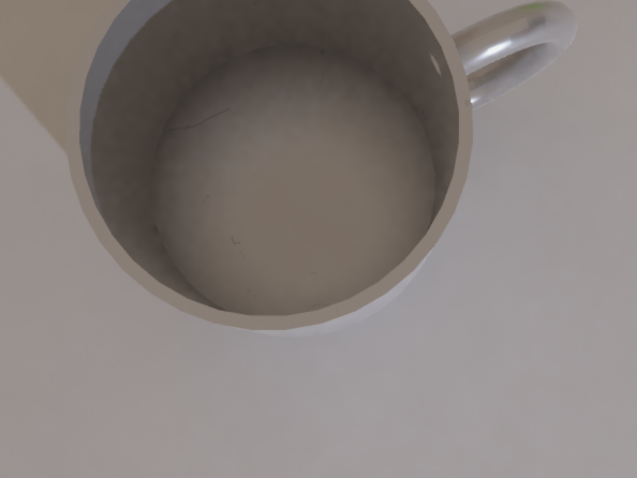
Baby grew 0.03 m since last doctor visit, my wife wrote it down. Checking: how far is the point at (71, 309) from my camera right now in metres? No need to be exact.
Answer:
About 0.44 m.
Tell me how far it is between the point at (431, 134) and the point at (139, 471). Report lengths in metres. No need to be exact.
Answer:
About 0.13 m.
